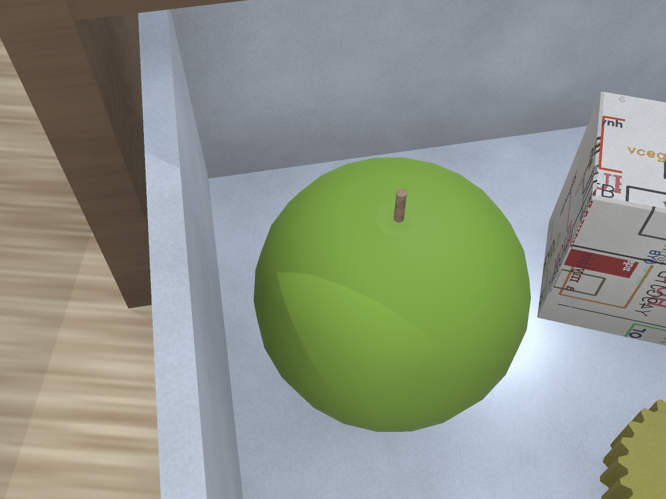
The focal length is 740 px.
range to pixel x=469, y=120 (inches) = 11
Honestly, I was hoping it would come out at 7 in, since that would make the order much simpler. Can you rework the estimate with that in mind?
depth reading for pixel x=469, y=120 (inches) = 11
